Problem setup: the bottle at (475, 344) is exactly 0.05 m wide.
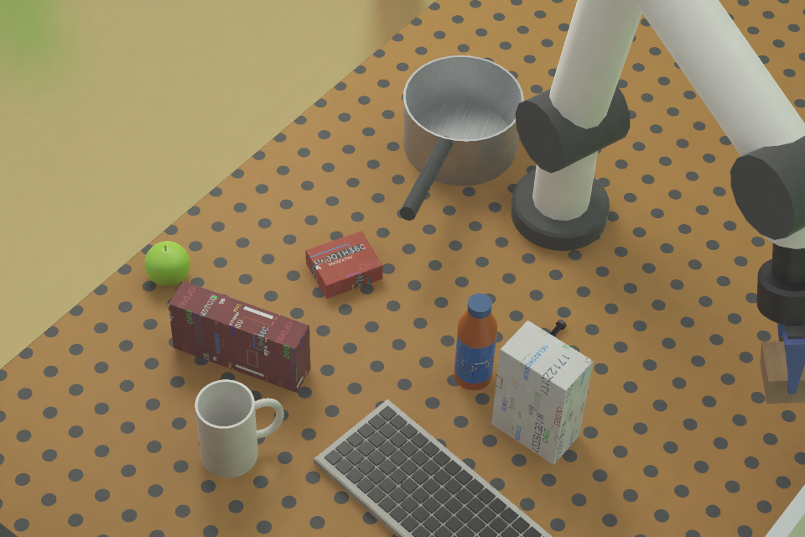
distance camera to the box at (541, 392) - 2.21 m
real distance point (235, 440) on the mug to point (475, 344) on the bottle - 0.34 m
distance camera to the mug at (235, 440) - 2.22 m
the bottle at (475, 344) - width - 0.05 m
